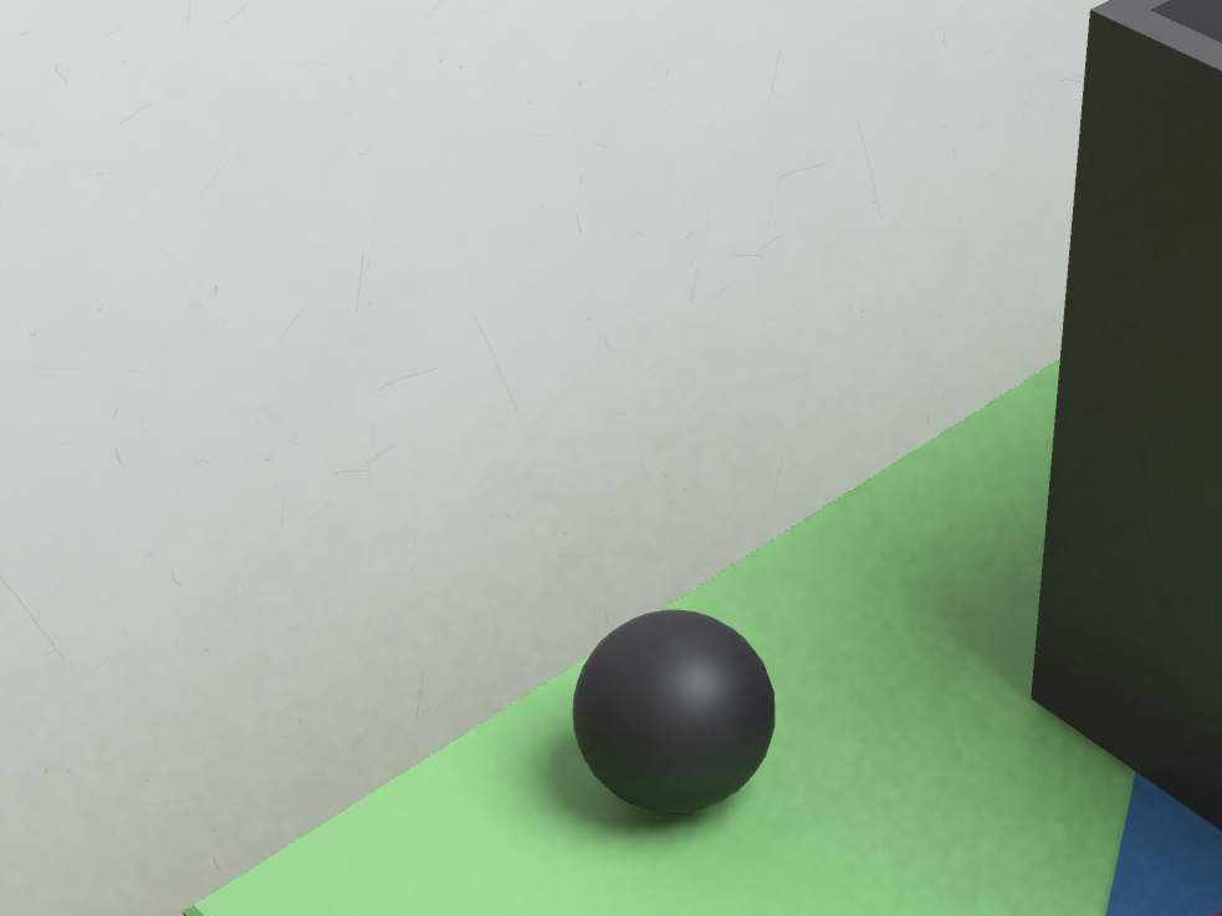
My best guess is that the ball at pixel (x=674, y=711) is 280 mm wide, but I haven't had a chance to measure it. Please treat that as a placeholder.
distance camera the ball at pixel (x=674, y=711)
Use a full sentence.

The z-distance from the camera to the ball at pixel (x=674, y=711) is 486 mm.

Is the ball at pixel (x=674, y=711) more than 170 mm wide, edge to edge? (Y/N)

N

